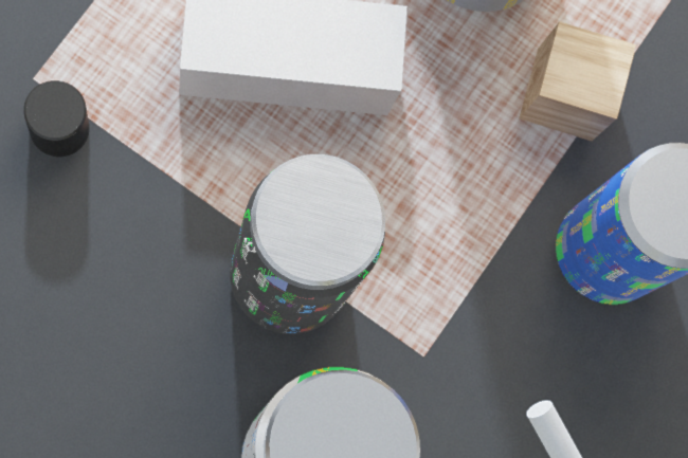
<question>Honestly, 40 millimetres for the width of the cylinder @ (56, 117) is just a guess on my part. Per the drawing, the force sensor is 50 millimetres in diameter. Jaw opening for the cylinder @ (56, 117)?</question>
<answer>34 millimetres</answer>
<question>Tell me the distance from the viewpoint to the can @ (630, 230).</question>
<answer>709 millimetres</answer>
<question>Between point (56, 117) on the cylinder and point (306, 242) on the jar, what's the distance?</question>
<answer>195 millimetres</answer>
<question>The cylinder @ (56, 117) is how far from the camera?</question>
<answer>779 millimetres</answer>
